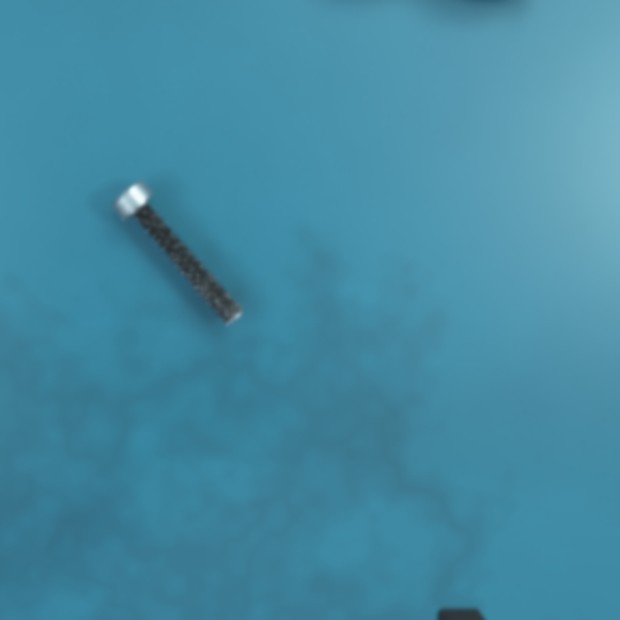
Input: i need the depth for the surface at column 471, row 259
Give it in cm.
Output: around 18.9 cm
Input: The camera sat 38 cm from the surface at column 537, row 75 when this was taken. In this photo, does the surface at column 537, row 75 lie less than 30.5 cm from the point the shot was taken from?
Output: no
